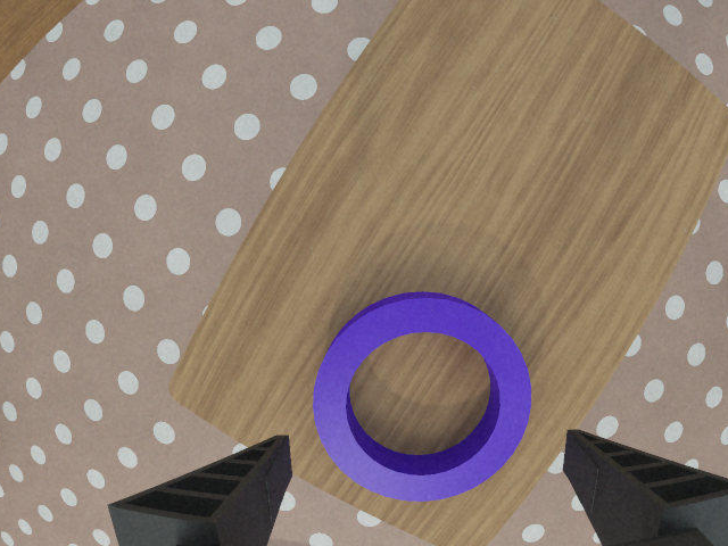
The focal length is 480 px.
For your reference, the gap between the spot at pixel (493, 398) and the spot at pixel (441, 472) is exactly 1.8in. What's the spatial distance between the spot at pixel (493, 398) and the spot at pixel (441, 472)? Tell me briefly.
As the crow flies, the spot at pixel (493, 398) to the spot at pixel (441, 472) is 1.8in.

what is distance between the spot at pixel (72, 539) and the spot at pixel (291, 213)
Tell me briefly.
The spot at pixel (72, 539) and the spot at pixel (291, 213) are 11.2in apart.

